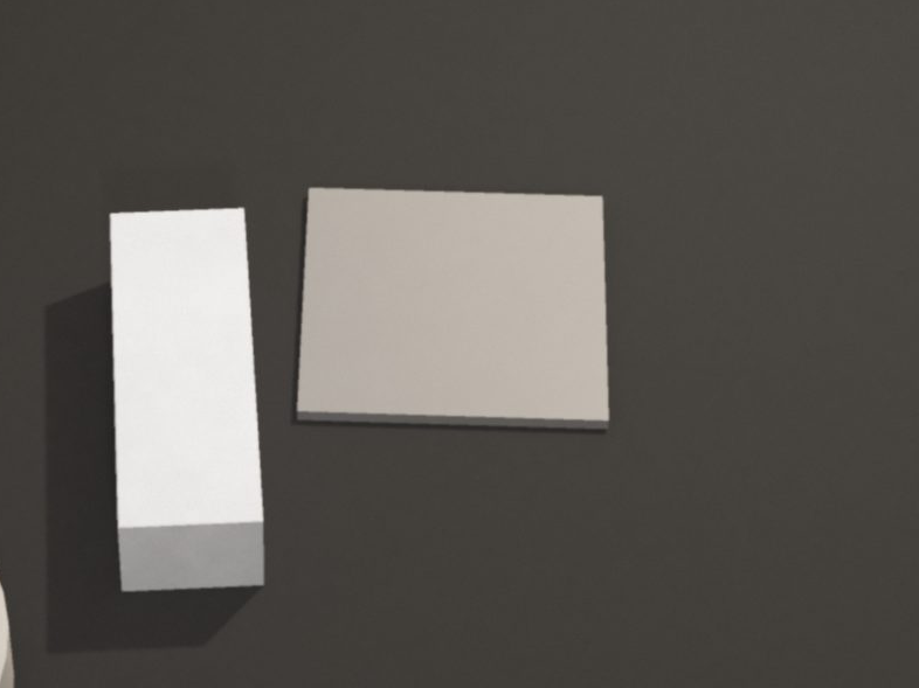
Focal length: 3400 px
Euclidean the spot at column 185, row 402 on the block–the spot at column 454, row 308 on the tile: 11.5 cm
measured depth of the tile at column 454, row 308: 115.7 cm
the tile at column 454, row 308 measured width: 10.3 cm
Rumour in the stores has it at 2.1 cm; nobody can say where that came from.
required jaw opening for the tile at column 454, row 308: 10.3 cm
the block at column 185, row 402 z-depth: 109 cm
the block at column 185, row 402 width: 4.5 cm
